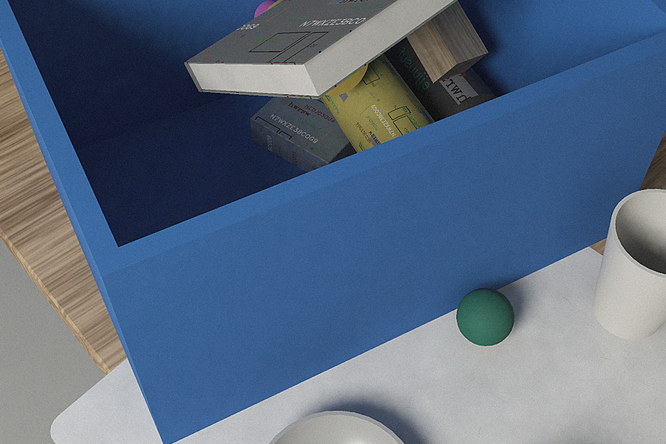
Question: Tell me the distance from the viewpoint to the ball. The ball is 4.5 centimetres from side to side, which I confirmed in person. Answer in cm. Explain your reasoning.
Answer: Physical span: about 4.5 cm (given)
Opposite edges: (464, 296), (506, 337)
Apparent span = sqrt((506 - 464)^2 + (337 - 296)^2) = 59 px
Focal length: about 900 px
Depth = focal length * physical span / apparent span = 900 * 4.5 / 59 = 68.6 cm
